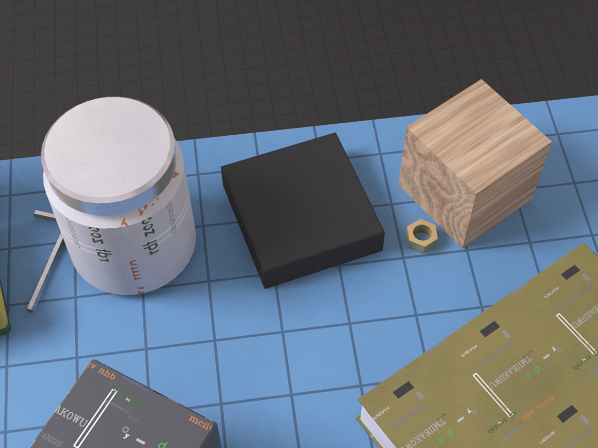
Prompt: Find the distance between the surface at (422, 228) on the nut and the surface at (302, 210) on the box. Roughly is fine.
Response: 3 inches

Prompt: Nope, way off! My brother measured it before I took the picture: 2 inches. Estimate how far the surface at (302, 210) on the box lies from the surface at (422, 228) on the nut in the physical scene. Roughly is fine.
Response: 2 inches

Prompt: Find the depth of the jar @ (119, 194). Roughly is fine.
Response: 14 inches

